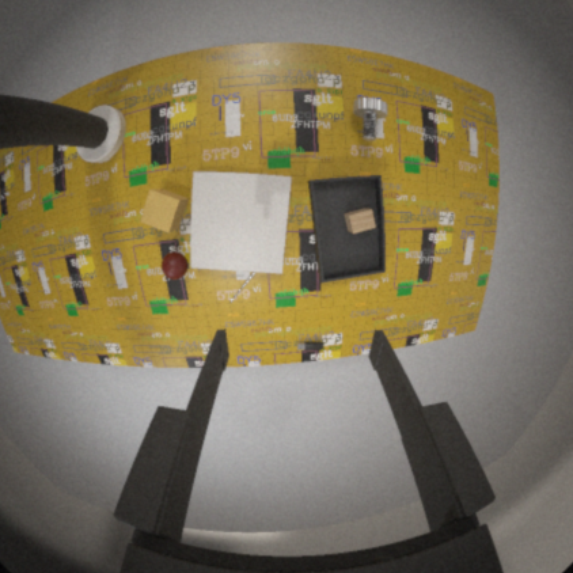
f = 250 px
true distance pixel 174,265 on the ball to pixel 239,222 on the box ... 106 mm.
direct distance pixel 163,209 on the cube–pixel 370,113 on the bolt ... 299 mm.
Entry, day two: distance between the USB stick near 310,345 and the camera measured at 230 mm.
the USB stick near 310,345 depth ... 230 mm.
